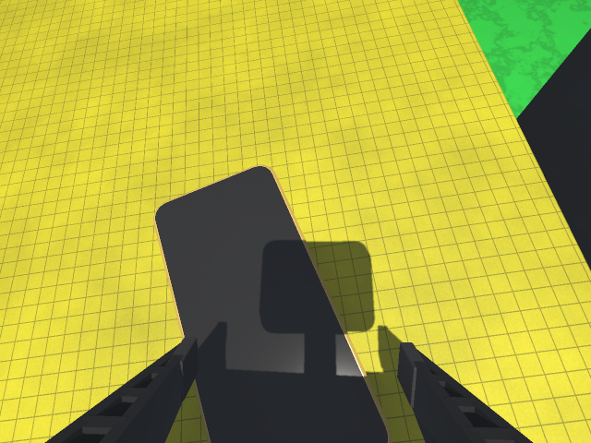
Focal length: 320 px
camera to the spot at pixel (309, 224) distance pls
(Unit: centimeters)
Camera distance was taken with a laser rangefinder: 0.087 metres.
8.7 centimetres.

